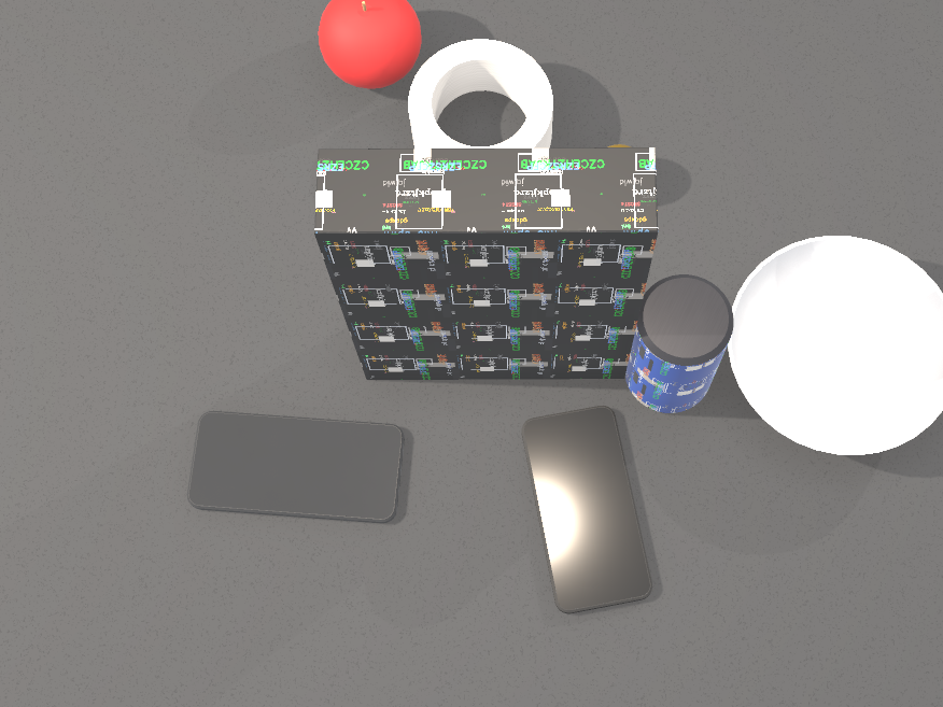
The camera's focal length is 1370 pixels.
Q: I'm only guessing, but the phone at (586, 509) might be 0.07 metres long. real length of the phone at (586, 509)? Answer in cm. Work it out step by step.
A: Depth ≈ 100.3 cm
Edges: (567, 412), (606, 606)
Apparent span = sqrt((606 - 567)^2 + (606 - 412)^2) = 198 px
Physical span = depth * apparent span / focal length = 100.3 * 198 / 1370 = 14.5 cm
